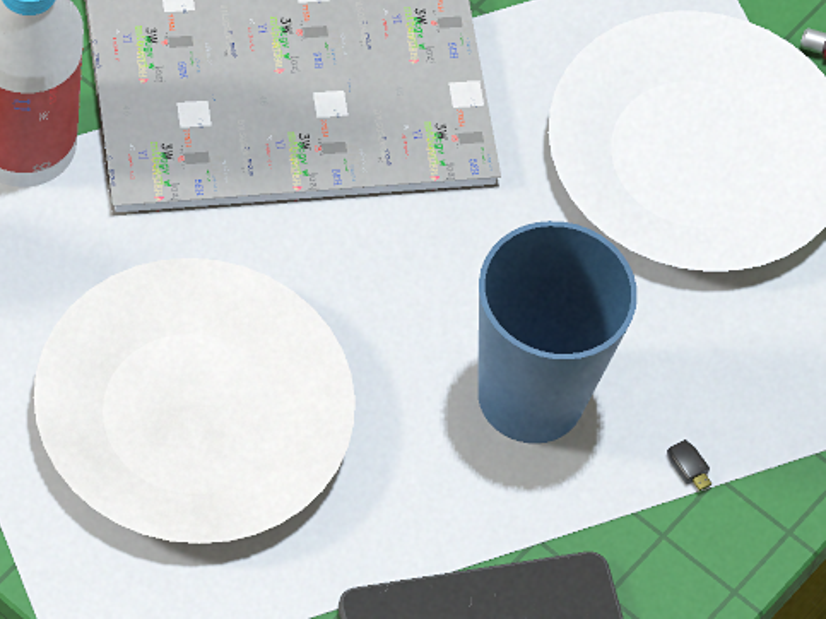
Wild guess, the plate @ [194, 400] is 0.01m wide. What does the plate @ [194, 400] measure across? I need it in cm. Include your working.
Distance ~ 222.5 cm
Edge pixels: (35, 400), (353, 400)
Span in pixels = 353 - 35 = 318 px
Focal length ~ 4280 px
Real span = distance * span in pixels / focal length = 222.5 * 318 / 4280 = 16.5 cm
